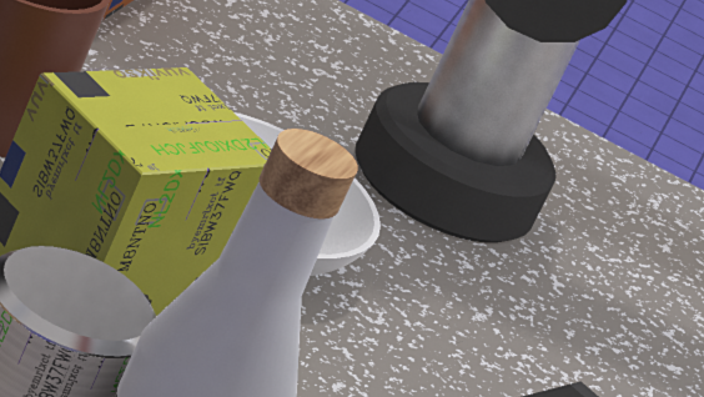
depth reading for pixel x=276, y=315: 1.21 m.
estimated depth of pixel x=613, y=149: 1.88 m.
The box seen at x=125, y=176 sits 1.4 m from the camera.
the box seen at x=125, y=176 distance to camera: 1.4 m.
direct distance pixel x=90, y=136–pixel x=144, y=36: 0.31 m.
